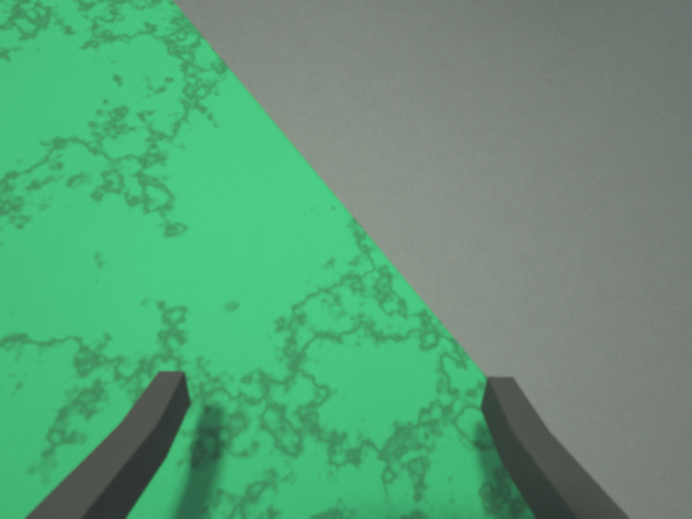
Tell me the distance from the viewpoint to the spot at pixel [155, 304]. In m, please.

Around 0.167 m.

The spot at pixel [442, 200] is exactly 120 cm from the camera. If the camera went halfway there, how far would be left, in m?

It works out to 0.6 m.

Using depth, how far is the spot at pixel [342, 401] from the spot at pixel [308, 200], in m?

Straight line: 0.098 m.

